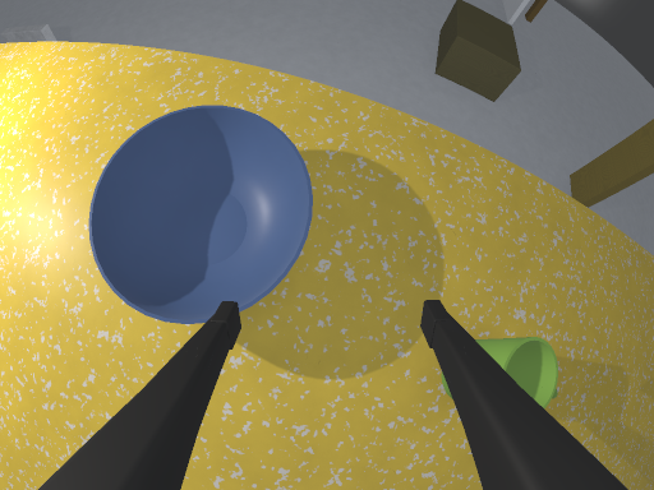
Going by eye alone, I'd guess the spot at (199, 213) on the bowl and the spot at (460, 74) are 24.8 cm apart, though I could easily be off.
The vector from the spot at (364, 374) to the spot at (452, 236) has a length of 17.6 cm.
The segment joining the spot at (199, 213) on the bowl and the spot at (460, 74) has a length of 171.7 cm.
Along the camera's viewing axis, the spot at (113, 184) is 24.3 cm out.
